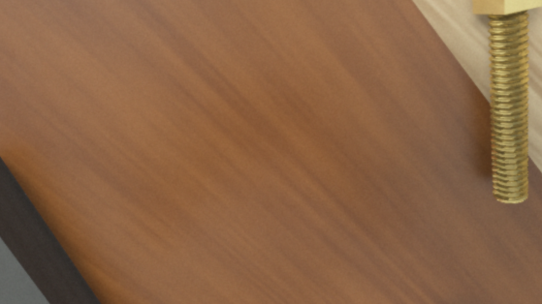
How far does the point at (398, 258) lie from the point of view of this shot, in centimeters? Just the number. 13
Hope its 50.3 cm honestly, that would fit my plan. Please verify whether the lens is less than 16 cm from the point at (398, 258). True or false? True
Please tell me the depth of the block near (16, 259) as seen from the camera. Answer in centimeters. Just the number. 10.8
